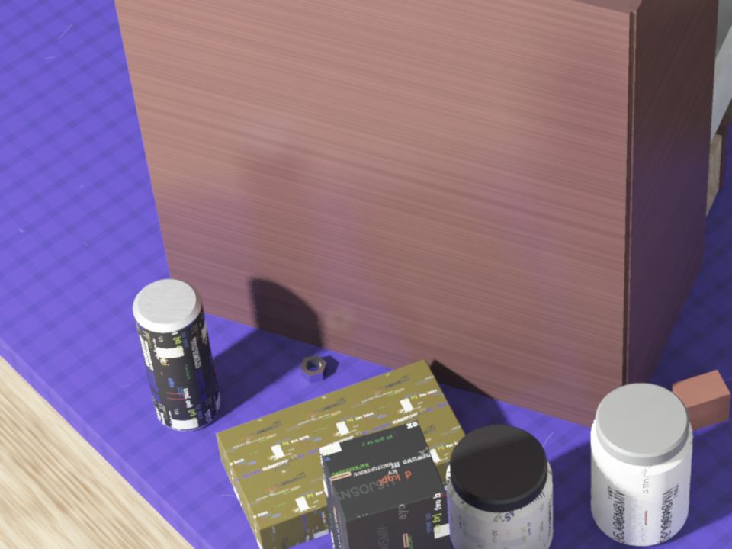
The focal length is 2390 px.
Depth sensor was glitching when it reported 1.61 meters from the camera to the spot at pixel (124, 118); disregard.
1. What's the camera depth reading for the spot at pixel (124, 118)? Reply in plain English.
2.15 meters from the camera.
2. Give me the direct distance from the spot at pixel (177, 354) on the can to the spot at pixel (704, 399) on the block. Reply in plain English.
Around 0.41 meters, point to point.
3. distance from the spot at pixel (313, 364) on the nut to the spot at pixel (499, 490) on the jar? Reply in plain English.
Estimated: 0.26 meters.
